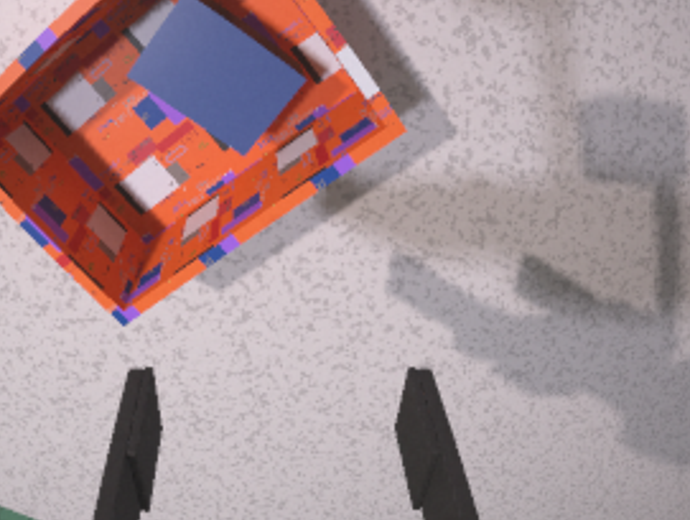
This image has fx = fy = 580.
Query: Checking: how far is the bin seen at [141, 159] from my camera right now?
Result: about 27.6 cm
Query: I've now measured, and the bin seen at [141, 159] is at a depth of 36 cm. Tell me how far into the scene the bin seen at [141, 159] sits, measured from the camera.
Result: 36 cm
